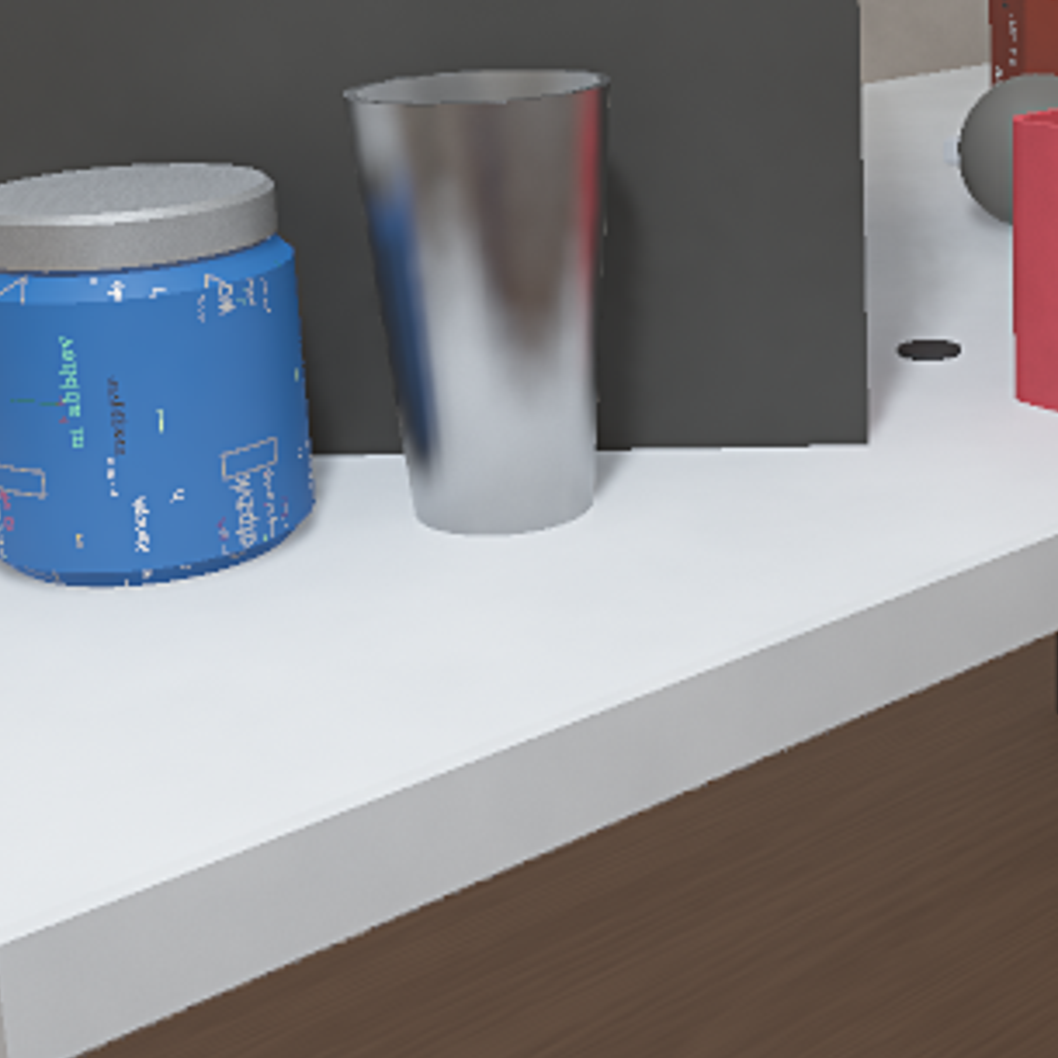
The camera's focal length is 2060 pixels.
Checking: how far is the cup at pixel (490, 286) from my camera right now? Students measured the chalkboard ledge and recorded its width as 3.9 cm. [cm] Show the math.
Physical size ~ 5.6 cm
Edge pixels: (379, 303), (598, 303)
Apparent size = 598 - 379 = 219 px
Distance = focal length * physical size / apparent size = 2060 * 5.6 / 219 = 52.7 cm
